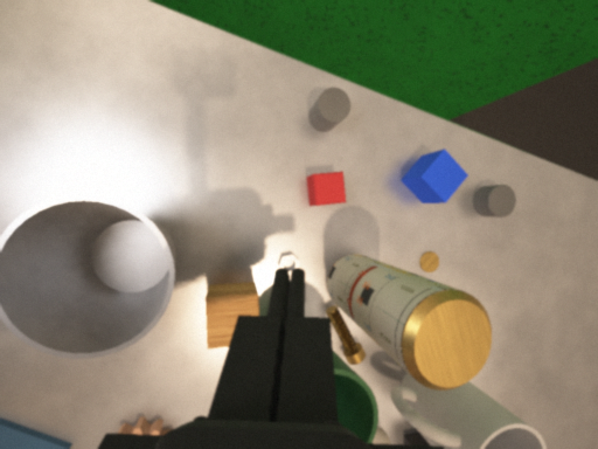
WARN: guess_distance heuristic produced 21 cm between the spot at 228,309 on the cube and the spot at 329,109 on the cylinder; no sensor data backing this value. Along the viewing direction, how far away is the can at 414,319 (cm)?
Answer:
The depth is 15 cm.
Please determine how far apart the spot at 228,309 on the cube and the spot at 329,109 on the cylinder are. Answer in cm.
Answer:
Straight line: 17.2 cm.
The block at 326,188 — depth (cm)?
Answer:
The camera is 24.6 cm from the block at 326,188.
